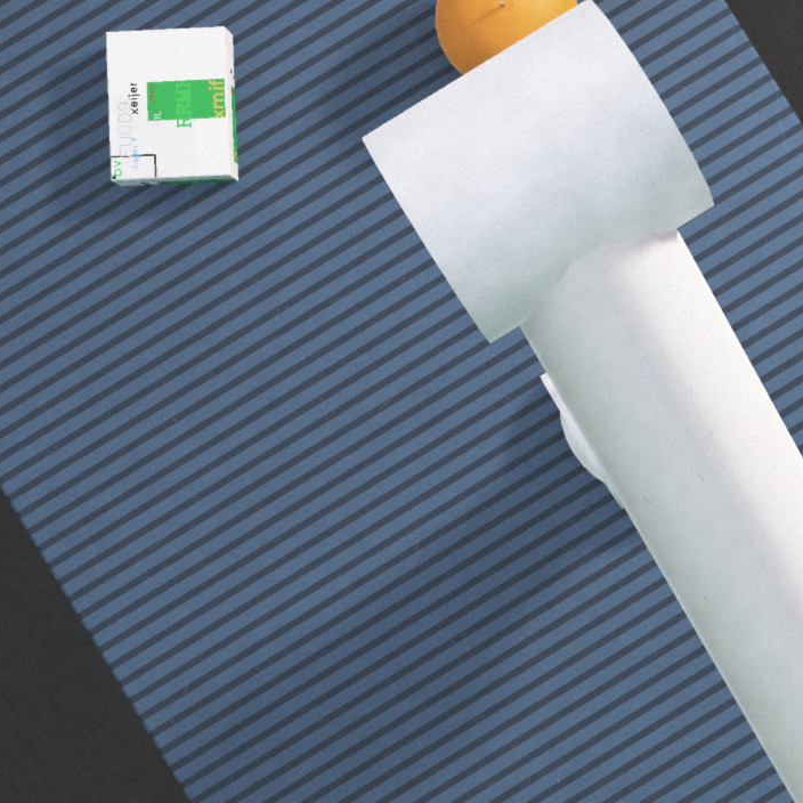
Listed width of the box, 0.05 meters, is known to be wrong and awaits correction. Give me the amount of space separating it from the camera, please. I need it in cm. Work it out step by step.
True span ≈ 7.3 cm
Edges: (108, 108), (234, 103)
Span in pixels = √((234 − 108)² + (108 − 103)²) = 126 px
Focal length ≈ 2260 px
Depth = focal length × true span / span in pixels = 2260 × 7.3 / 126 = 130.9 cm
